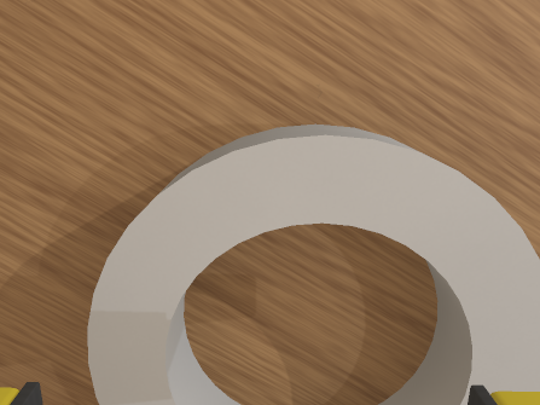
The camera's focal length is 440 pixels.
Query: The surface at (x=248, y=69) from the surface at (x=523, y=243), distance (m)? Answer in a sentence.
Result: The distance from the surface at (x=248, y=69) to the surface at (x=523, y=243) is 0.077 meters.
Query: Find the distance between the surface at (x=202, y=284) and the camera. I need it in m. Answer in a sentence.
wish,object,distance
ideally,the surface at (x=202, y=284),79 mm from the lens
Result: The depth at the surface at (x=202, y=284) is 0.131 meters.
